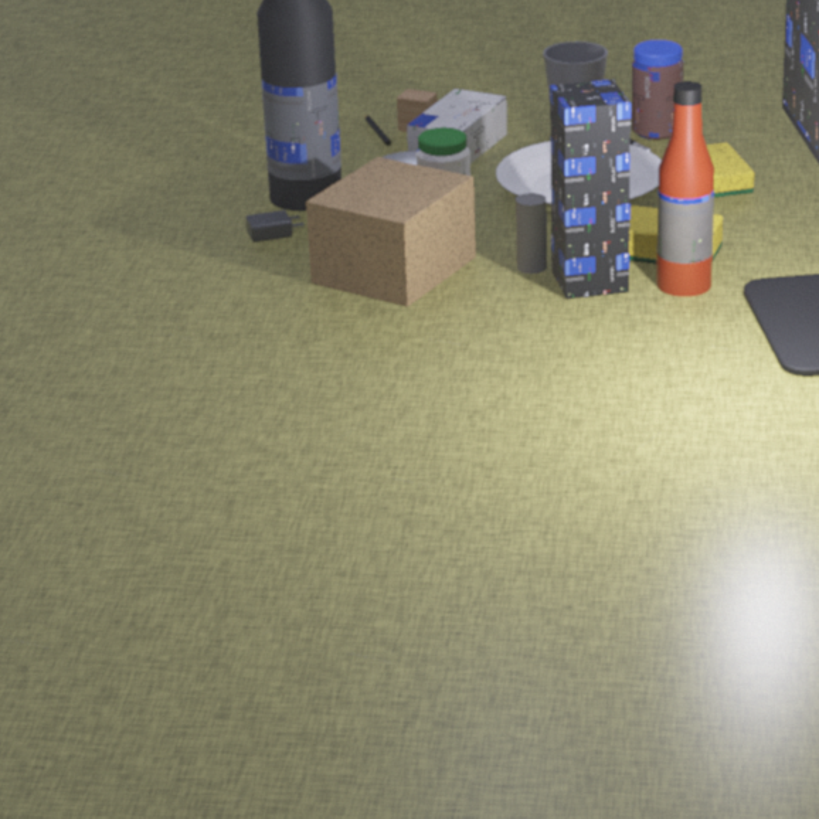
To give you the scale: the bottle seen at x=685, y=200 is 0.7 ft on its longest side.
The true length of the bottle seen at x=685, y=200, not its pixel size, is 0.7 ft.
